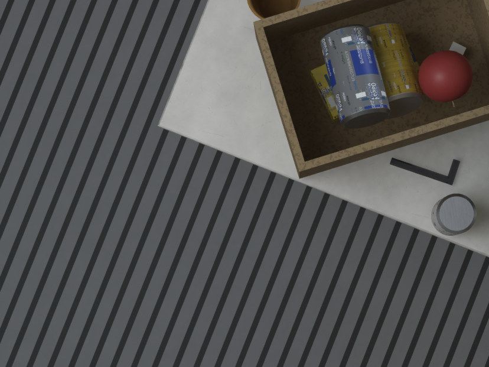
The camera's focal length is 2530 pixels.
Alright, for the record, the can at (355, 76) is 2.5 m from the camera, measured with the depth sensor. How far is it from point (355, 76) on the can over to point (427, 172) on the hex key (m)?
0.2 m
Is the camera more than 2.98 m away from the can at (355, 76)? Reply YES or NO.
NO
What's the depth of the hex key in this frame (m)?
2.65 m
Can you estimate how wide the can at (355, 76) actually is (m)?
0.05 m
